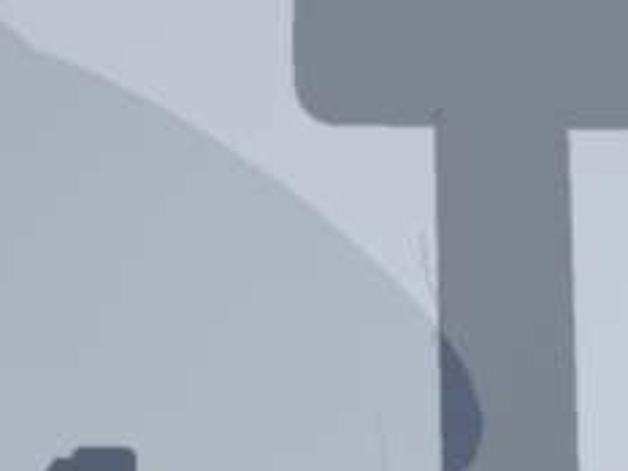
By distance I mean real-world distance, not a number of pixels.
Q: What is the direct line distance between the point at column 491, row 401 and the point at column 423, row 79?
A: 1.7 inches
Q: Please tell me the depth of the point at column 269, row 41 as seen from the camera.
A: 6.9 inches
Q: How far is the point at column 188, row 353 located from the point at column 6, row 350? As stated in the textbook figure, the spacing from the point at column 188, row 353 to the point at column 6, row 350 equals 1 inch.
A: 1 inch
